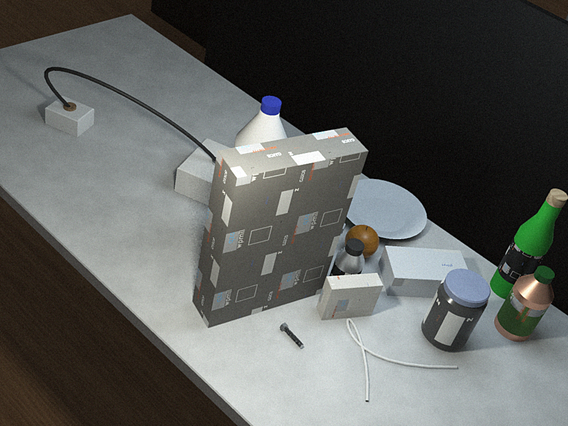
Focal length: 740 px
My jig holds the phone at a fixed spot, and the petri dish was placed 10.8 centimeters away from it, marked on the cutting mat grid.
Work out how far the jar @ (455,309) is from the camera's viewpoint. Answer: 115.8 centimeters
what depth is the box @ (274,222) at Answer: 106.7 centimeters
